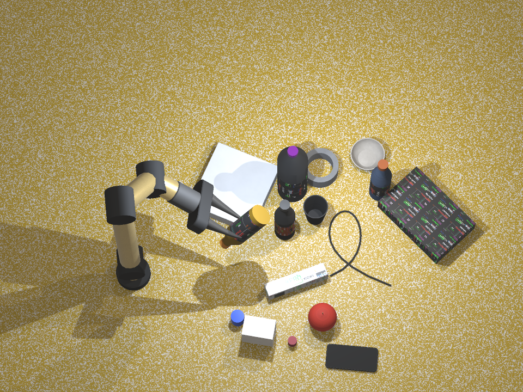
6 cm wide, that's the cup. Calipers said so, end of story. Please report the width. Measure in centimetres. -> 6 cm
